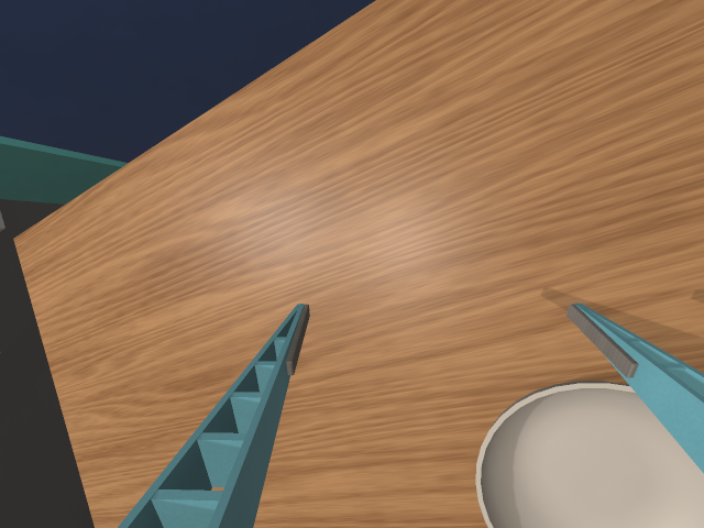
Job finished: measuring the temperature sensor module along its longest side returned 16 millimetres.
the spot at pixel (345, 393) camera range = 280 millimetres.
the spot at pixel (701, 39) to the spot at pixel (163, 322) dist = 462 millimetres.
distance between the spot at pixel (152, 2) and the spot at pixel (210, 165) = 207 millimetres.
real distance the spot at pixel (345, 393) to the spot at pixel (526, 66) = 270 millimetres.
